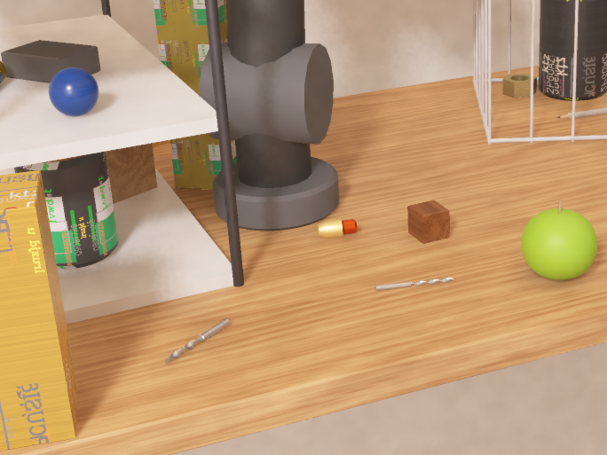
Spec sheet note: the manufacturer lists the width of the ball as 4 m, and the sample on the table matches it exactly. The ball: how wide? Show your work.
4 m can't be right, so I'll go by the picture.
Distance ≈ 84.3 cm
Opposite edges: (49, 91), (98, 91)
Span in pixels = 98 − 49 = 49 px
Focal length ≈ 1050 px
True span = distance × span in pixels ÷ focal length = 84.3 × 49 ÷ 1050 = 3.9 cm
